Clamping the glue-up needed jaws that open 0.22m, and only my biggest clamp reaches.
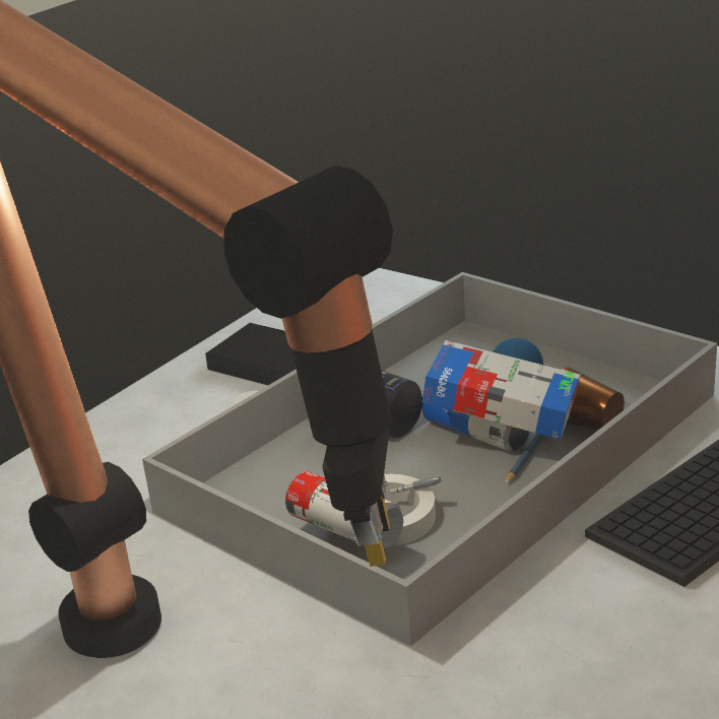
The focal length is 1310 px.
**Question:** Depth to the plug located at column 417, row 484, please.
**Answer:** ~1.49m

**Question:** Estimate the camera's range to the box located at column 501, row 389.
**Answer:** ~1.53m

